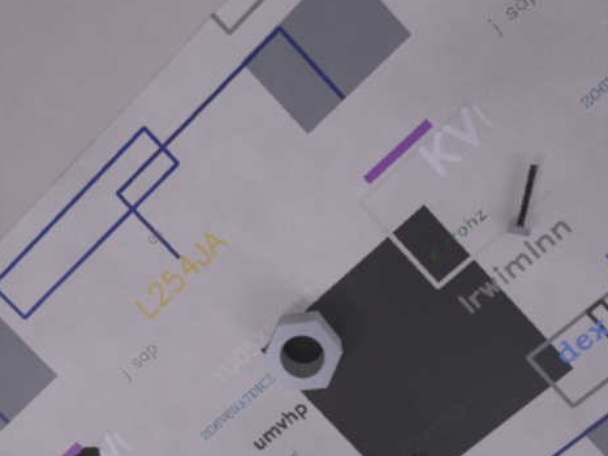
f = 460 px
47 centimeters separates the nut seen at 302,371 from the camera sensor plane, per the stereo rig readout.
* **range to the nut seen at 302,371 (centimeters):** 47
